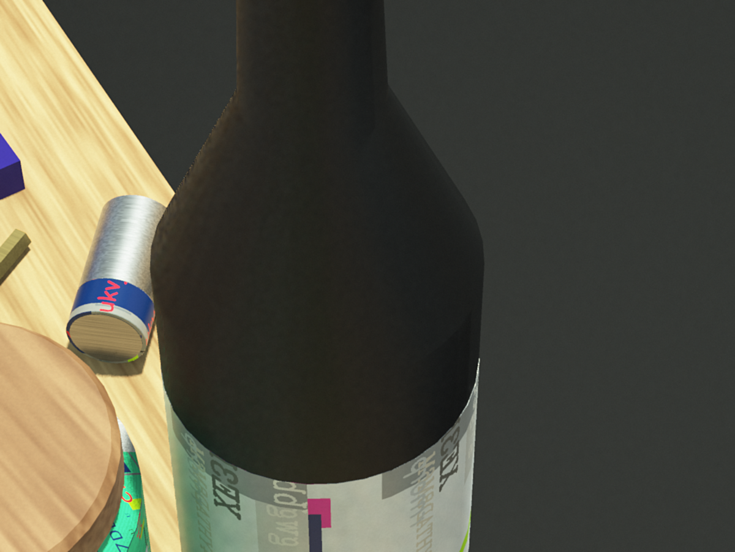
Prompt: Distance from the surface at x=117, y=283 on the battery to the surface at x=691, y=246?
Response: 0.896 m

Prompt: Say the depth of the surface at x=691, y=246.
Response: 1.577 m

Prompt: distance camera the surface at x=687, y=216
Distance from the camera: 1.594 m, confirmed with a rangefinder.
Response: 1.594 m

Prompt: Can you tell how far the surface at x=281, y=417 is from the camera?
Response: 0.514 m

